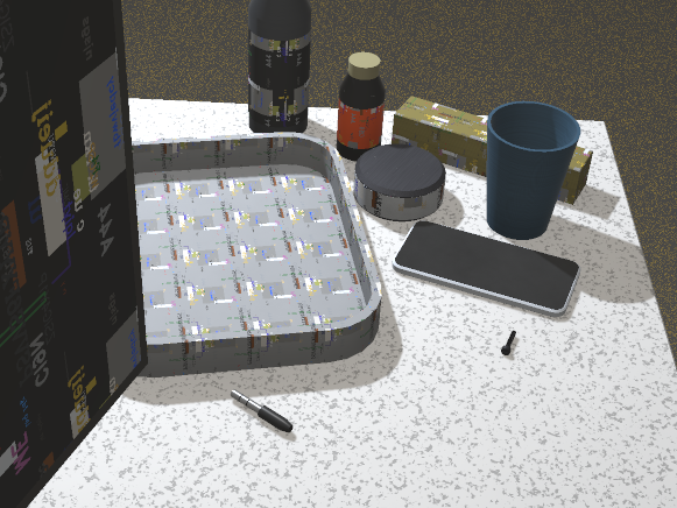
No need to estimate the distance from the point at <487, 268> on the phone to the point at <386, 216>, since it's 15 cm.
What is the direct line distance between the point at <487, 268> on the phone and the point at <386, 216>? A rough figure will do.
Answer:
15 cm
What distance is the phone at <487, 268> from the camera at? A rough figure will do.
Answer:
Roughly 139 cm
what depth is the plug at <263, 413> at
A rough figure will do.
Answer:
Roughly 119 cm
